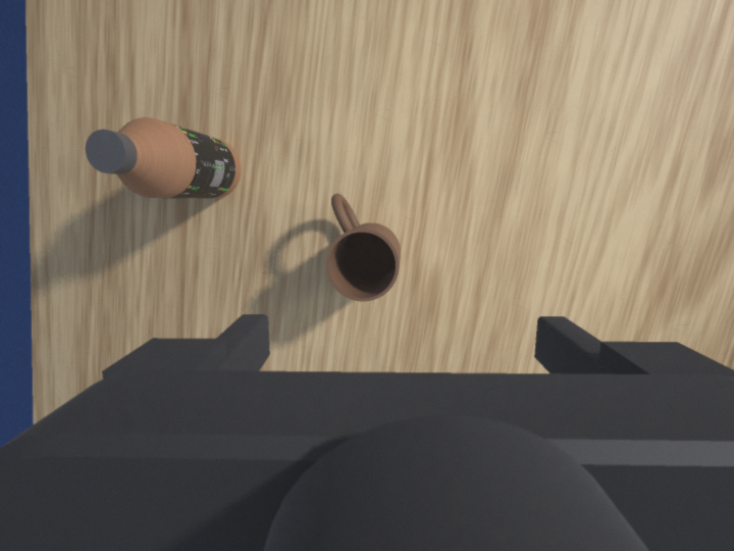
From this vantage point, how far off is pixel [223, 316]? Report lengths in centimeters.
Maybe 47.6 cm.
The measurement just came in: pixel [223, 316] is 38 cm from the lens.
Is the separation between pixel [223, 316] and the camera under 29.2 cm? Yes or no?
no
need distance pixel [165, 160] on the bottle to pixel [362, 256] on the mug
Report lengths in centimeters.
Straight line: 16.6 cm.
